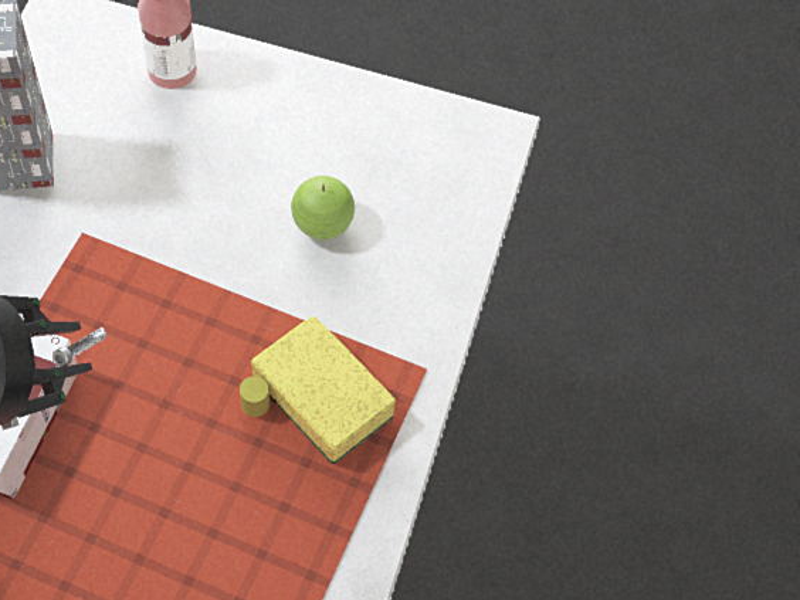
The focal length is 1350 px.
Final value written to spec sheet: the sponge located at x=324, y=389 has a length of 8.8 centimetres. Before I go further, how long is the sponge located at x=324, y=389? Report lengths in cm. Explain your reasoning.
Actual size ≈ 8.8 cm (given)
So the length is 8.8 cm.
